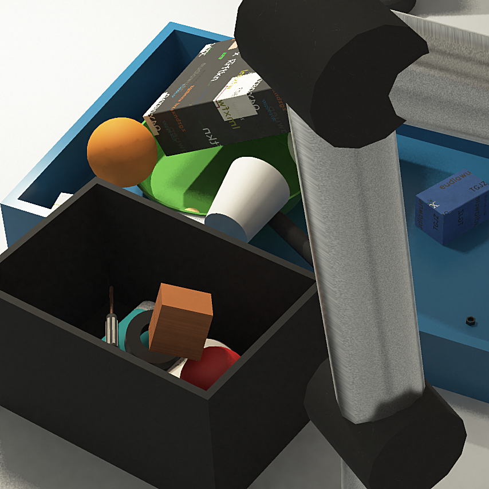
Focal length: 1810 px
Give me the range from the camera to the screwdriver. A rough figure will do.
Approximately 191cm.
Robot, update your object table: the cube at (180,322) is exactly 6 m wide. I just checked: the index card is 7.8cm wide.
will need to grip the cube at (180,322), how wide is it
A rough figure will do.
About 6cm, going by the photo. Is 6 m a typo?
